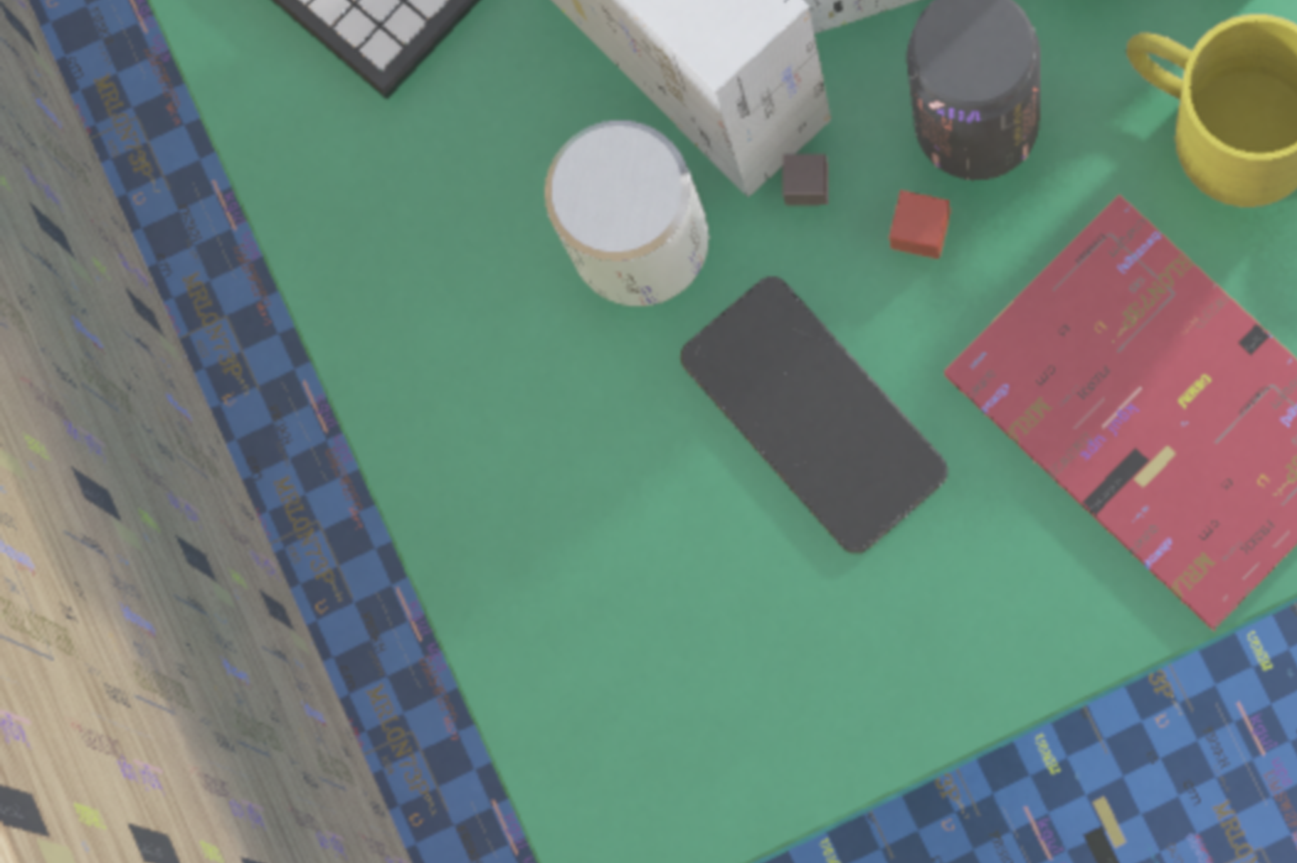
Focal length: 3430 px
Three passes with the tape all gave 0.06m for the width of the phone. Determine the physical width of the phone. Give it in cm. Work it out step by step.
Actual span ~ 6.0 cm, as given
No estimate is needed, so the answer is 6.0 cm.
